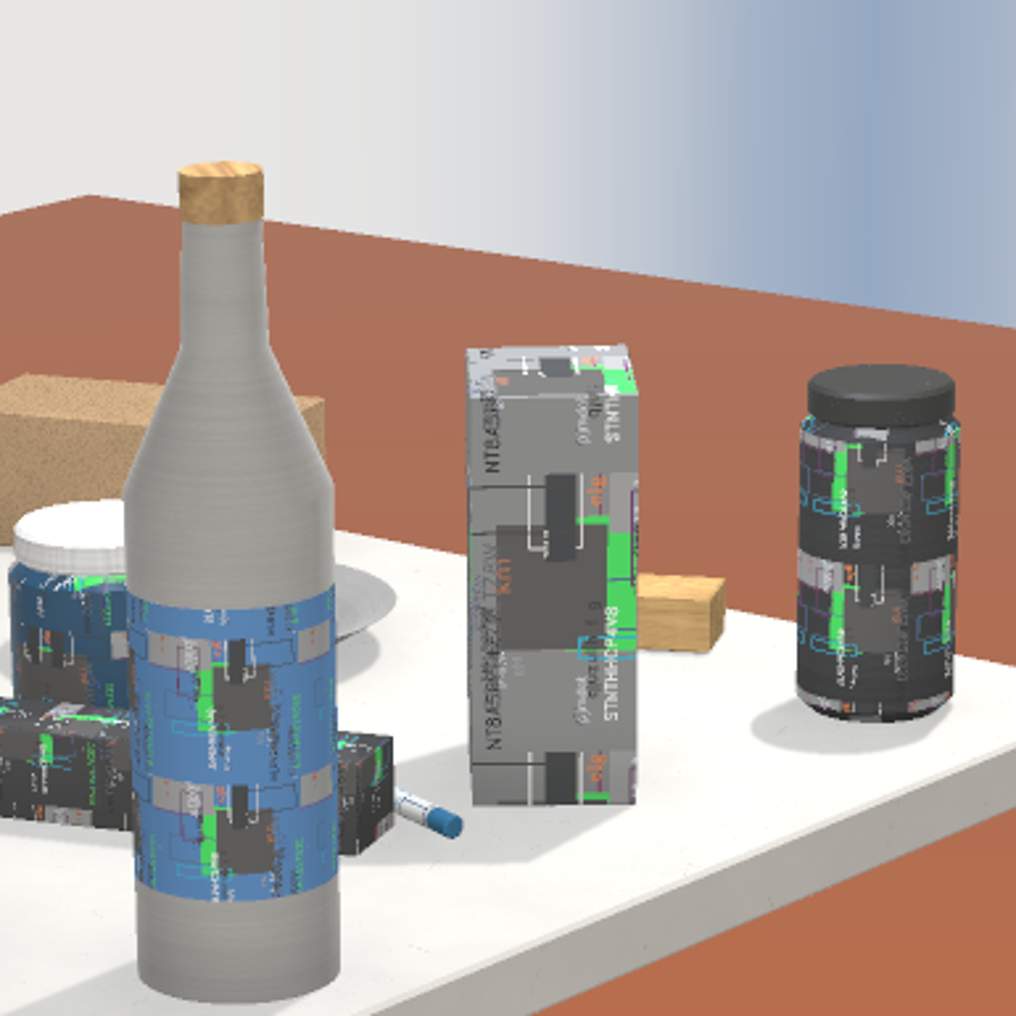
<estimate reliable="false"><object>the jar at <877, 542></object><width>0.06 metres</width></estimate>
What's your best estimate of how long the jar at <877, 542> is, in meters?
approx. 0.15 metres
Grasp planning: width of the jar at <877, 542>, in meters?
approx. 0.07 metres
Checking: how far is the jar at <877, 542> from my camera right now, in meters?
approx. 2.01 metres
